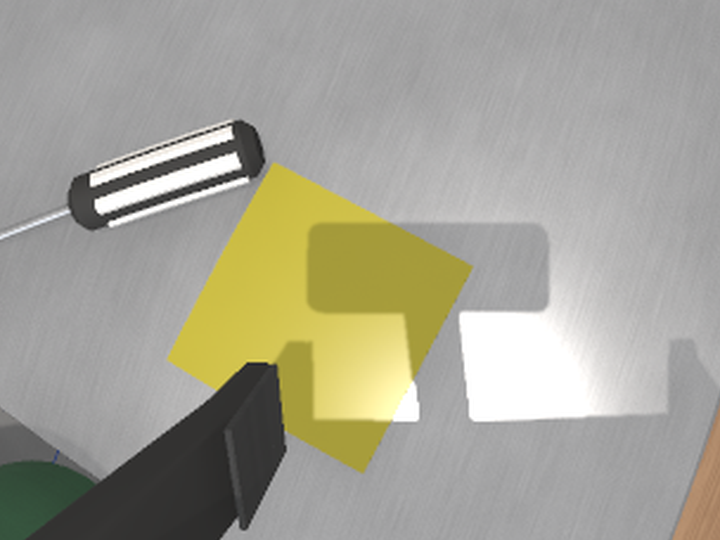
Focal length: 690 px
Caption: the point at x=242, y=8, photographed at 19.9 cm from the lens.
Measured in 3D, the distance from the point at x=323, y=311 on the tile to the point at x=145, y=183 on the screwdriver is 5.8 cm.
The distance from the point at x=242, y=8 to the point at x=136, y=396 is 11.8 cm.
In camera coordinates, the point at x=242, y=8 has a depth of 19.9 cm.
